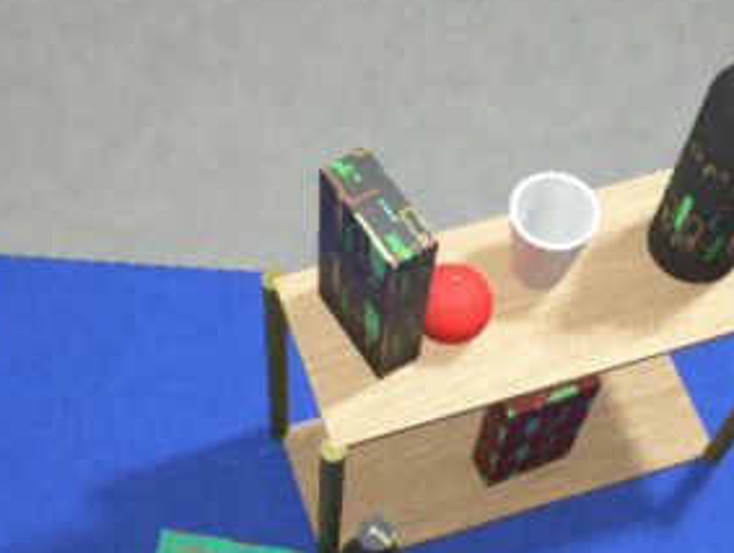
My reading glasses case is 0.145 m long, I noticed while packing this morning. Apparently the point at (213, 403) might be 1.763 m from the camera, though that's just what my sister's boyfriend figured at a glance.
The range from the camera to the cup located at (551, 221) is 1.106 m.
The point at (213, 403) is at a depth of 1.392 m.
